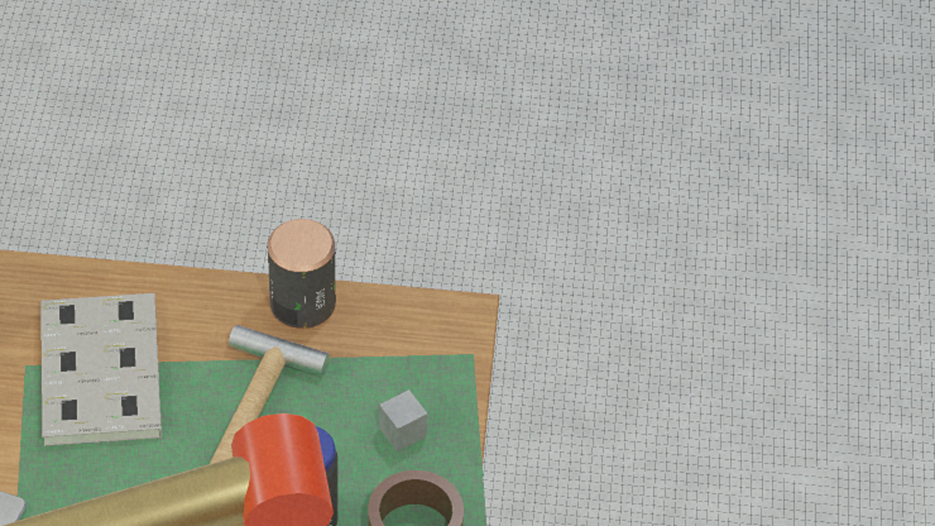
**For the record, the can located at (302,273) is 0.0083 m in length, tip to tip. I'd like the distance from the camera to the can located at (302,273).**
approximately 2.51 m

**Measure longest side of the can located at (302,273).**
It looks closer to 0.12 m, so I'd double-check that 0.0083 m.

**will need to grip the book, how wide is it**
approximately 0.13 m

